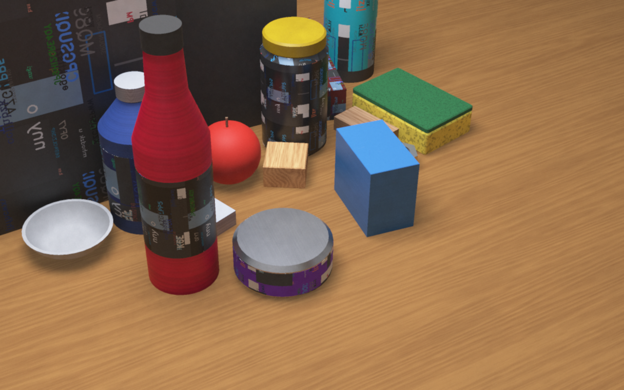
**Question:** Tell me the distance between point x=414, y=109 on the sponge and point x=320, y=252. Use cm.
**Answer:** 25.1

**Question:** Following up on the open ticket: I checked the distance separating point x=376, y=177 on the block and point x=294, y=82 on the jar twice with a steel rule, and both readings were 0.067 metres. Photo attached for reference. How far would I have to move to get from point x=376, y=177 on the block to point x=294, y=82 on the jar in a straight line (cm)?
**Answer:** 6.7

